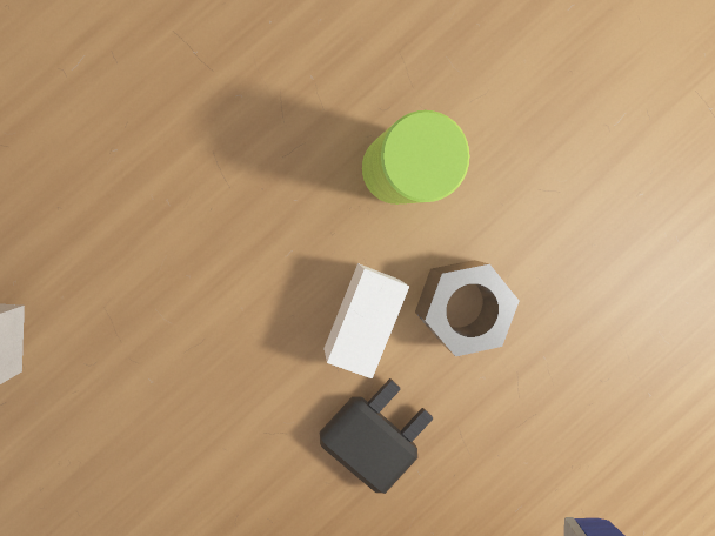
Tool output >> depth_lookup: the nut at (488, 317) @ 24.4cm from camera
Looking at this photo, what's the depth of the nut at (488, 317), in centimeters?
24.4cm
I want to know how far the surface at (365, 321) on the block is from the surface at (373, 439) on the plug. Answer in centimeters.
5.9cm
